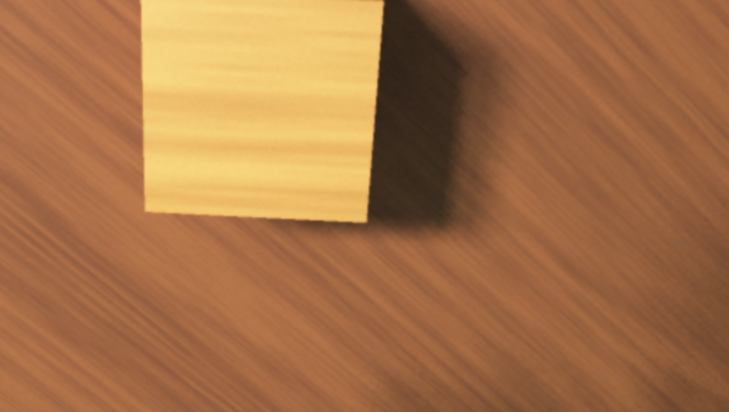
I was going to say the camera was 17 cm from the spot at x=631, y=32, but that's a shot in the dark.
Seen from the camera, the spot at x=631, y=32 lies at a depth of 23.9 cm.
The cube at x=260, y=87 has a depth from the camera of 19 cm.
